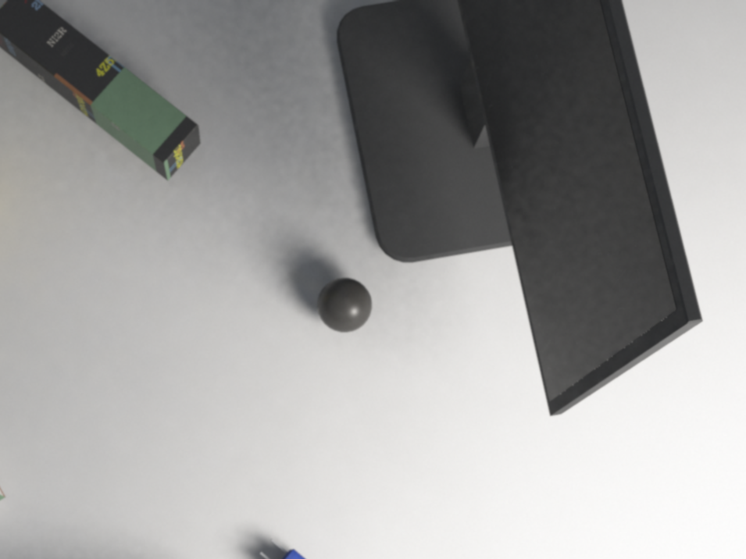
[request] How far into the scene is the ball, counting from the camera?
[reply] 106.8 cm
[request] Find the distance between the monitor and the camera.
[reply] 87.6 cm
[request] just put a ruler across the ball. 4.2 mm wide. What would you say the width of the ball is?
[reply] Roughly 4.2 cm. The 4.2 mm figure must have the wrong number or unit.
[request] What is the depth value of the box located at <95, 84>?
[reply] 110.7 cm
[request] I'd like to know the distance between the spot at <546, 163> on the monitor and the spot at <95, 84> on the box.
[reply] 39.1 cm
